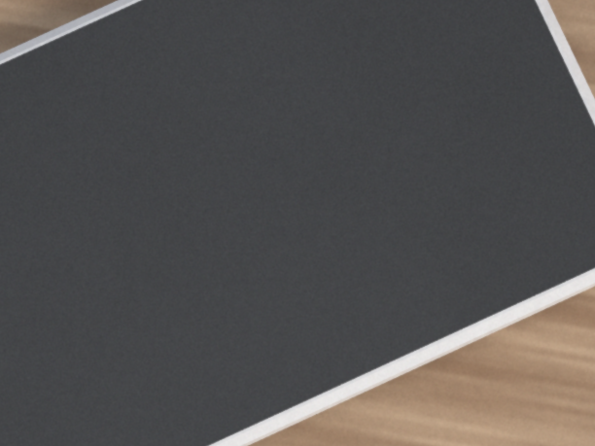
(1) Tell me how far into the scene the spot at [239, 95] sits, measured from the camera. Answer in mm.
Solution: 570 mm
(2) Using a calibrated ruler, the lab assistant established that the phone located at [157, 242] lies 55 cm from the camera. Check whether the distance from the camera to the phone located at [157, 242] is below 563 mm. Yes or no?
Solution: yes
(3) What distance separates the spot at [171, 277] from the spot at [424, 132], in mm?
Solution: 46 mm
